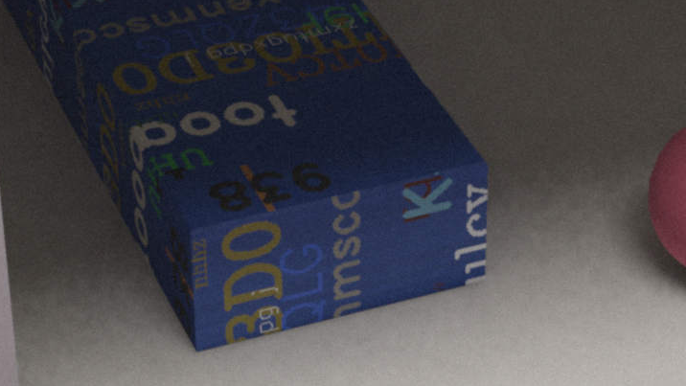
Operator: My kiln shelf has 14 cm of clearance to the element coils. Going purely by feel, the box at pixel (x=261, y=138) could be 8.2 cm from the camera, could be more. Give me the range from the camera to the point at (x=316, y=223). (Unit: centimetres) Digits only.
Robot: 65.2
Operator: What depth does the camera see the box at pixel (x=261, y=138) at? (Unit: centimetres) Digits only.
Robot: 67.1
